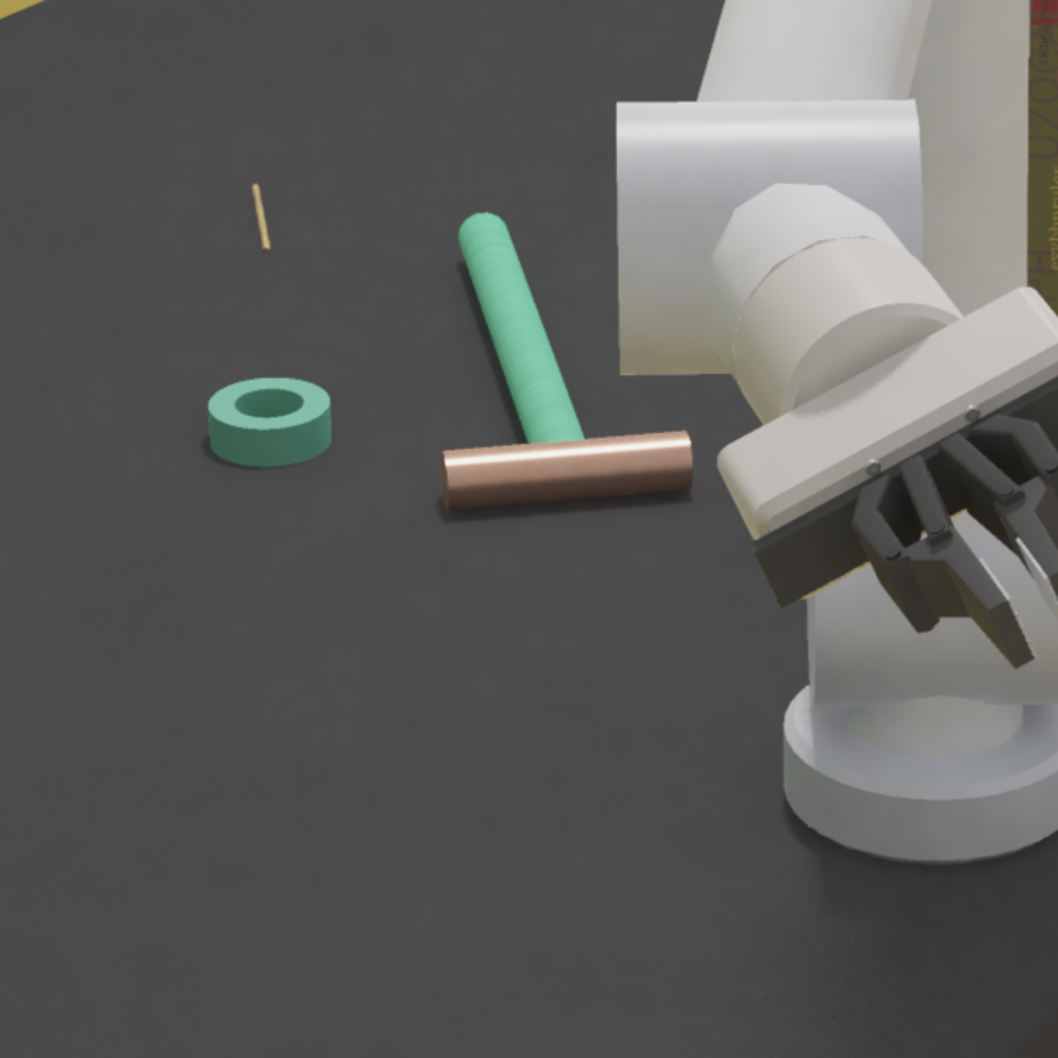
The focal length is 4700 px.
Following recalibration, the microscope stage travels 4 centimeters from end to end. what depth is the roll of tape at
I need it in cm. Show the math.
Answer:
Physical size ≈ 5.5 cm
Endpoints: (209, 422), (330, 422)
Size in pixels = 330 - 209 = 121 px
Distance from the camera = focal length × physical size / size in pixels = 4700 × 5.5 / 121 = 213.6 cm
